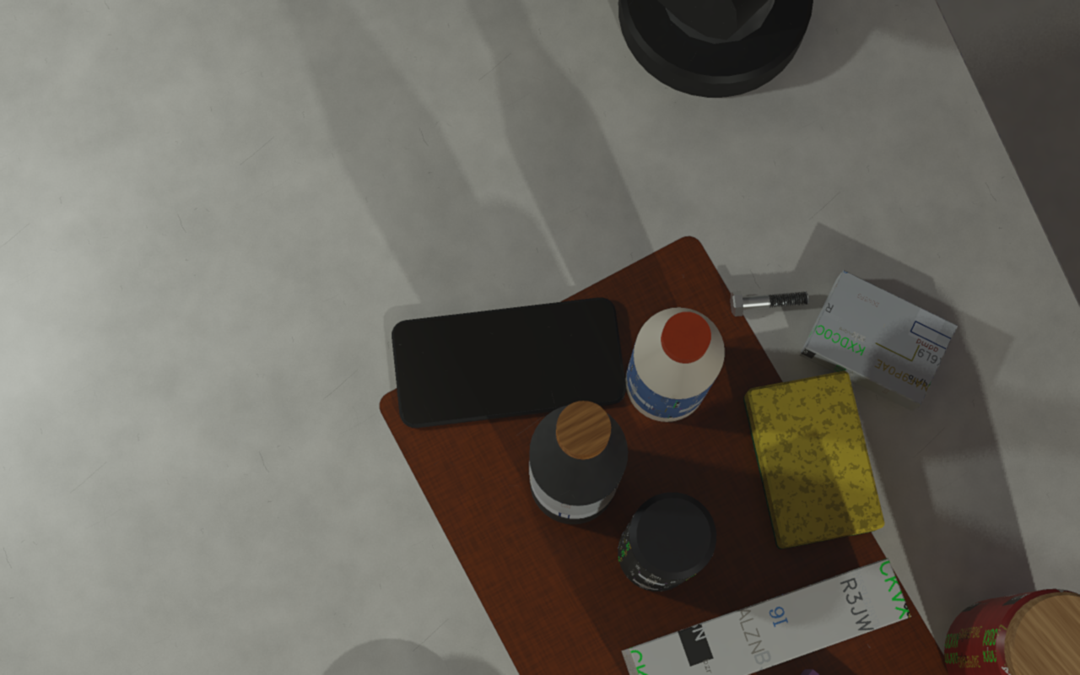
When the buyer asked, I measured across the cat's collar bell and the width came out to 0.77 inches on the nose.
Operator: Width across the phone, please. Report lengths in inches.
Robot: 3 inches
